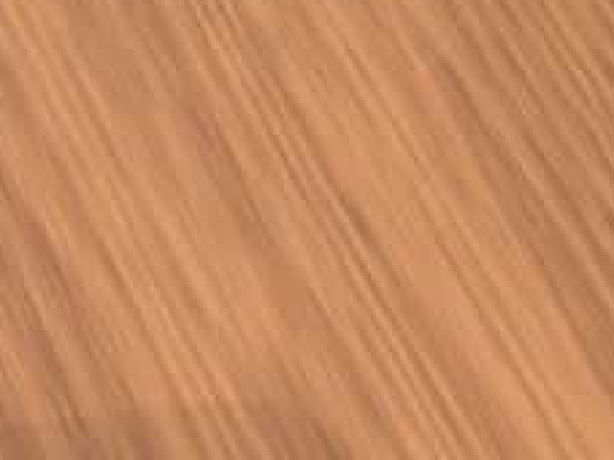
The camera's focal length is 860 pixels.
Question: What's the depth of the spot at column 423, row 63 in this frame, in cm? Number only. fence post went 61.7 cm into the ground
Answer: 13

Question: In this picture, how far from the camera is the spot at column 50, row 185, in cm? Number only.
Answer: 11.3

